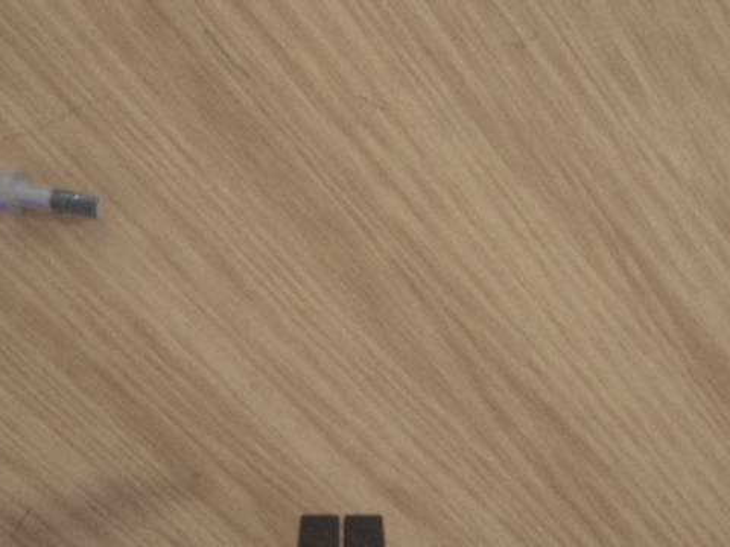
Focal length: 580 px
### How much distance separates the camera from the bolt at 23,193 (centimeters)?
approximately 12.9 centimeters

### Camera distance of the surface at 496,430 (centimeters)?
approximately 16.3 centimeters

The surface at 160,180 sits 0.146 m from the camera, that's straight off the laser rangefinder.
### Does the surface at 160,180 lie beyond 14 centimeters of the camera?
yep

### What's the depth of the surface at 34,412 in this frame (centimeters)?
approximately 16.5 centimeters

